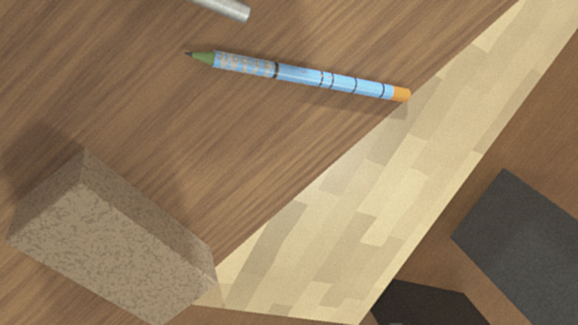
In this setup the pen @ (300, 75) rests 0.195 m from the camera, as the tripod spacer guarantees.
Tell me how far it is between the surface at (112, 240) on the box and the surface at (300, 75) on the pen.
It comes to 0.108 m.
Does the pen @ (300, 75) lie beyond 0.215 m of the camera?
No.
